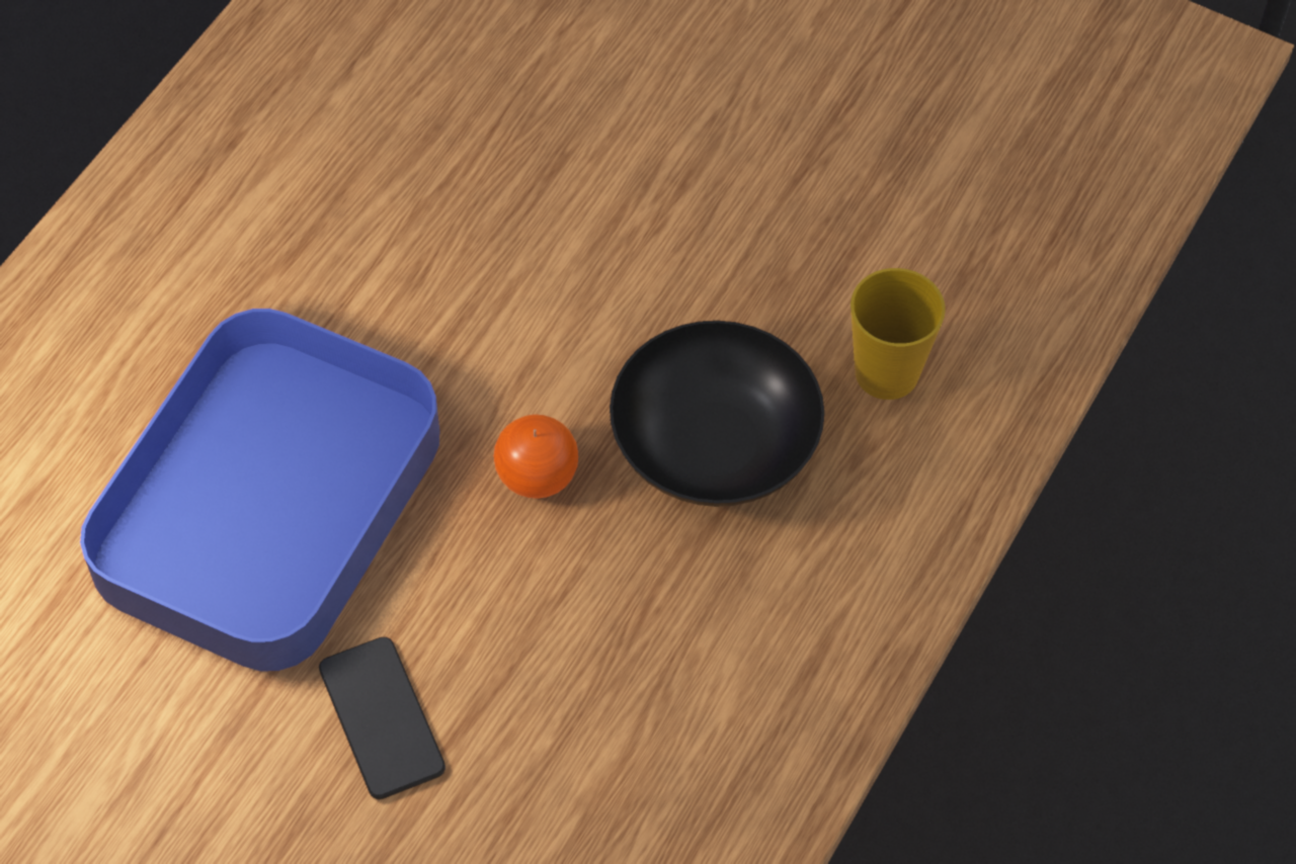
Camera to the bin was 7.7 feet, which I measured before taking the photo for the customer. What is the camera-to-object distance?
7.7 feet

